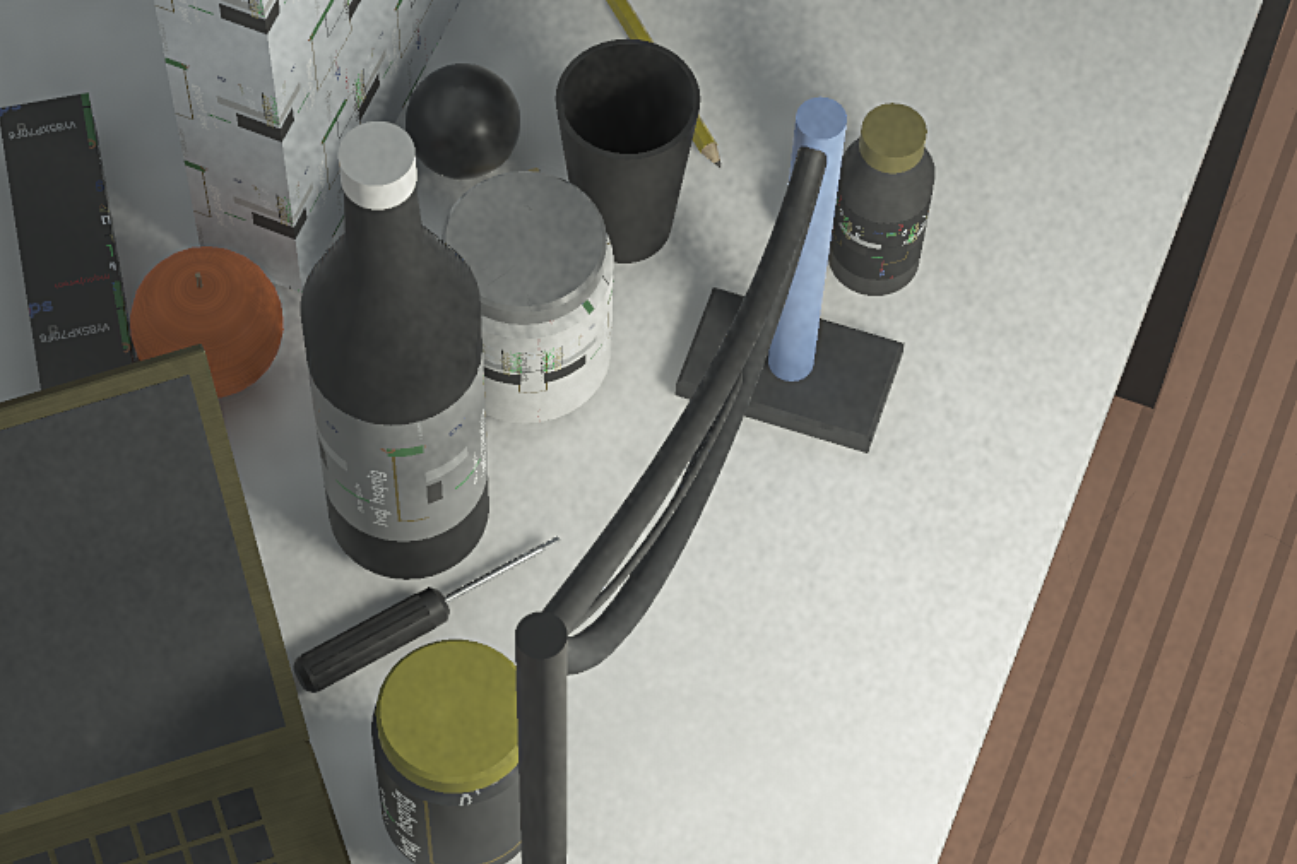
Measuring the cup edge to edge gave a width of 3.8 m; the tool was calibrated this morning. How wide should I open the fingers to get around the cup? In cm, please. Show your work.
3.8 m can't be right, so I'll go by the picture.
Distance: about 151.4 cm
Edges: (563, 151), (688, 151)
Size in pixels = 688 - 563 = 125 px
Focal length: about 3280 px
True size = distance * size in pixels / focal length = 151.4 * 125 / 3280 = 5.8 cm
